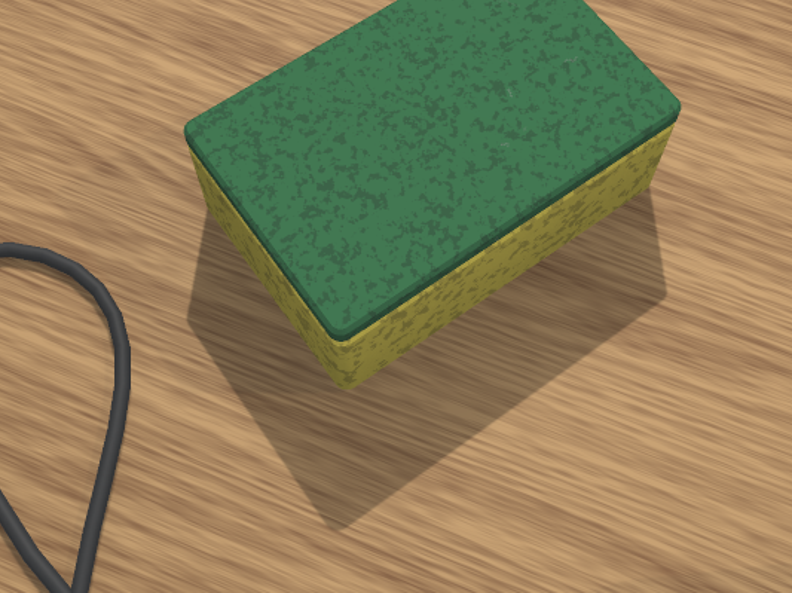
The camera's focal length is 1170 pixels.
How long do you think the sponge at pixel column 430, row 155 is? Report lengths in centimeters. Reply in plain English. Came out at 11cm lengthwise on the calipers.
The span of the sponge at pixel column 430, row 155 along its longest direction is 11cm.
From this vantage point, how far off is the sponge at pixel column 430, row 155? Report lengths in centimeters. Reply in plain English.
Relative to the camera, the sponge at pixel column 430, row 155 sits at a depth of 28.2cm.
